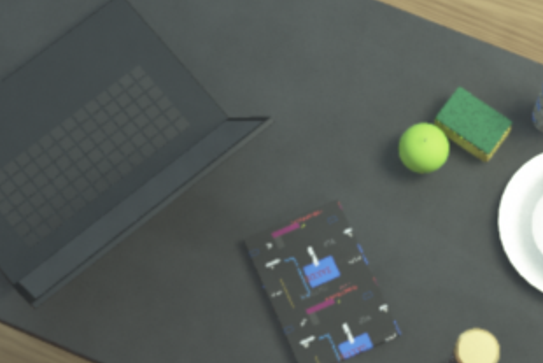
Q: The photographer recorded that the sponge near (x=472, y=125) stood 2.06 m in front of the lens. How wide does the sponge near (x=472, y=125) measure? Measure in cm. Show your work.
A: Depth ≈ 206.0 cm (as stated)
Edge pixels: (445, 105), (499, 142)
Size in the image = sqrt((499 - 445)^2 + (142 - 105)^2) = 65 px
Focal length ≈ 1590 px
Physical size = depth * size in the image / focal length = 206.0 * 65 / 1590 = 8.4 cm
